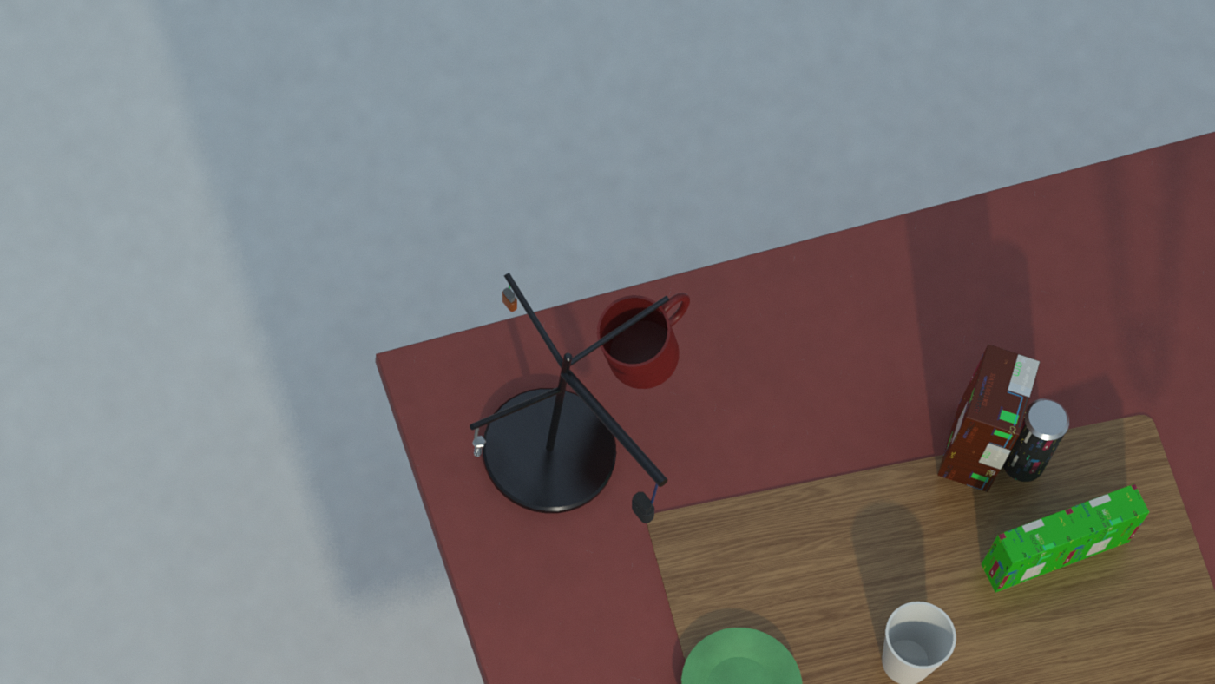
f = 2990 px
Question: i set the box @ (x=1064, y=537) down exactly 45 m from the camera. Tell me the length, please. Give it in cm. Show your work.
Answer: 45 m can't be right, so I'll go by the picture.
Distance: about 349.5 cm
Opposite edges: (984, 568), (1146, 506)
Size in pixels = sqrt((1146 - 984)^2 + (568 - 506)^2) = 173 px
Real size = distance * size in pixels / focal length = 349.5 * 173 / 2990 = 20.2 cm
